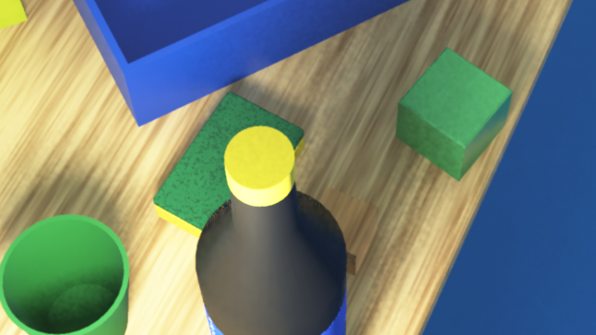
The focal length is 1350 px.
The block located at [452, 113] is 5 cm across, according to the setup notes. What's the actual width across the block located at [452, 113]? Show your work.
True size = 5.0 cm (given)
So the width is 5.0 cm.
